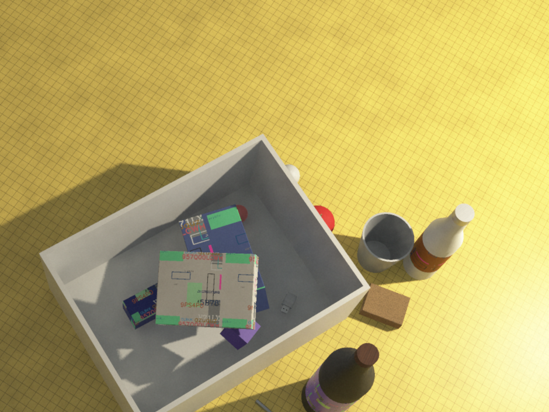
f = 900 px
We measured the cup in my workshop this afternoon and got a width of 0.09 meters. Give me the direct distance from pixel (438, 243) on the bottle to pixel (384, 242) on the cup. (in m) Approx. 0.14 meters.
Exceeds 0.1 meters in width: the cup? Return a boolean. False
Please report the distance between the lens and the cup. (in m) Approx. 1.39 meters.
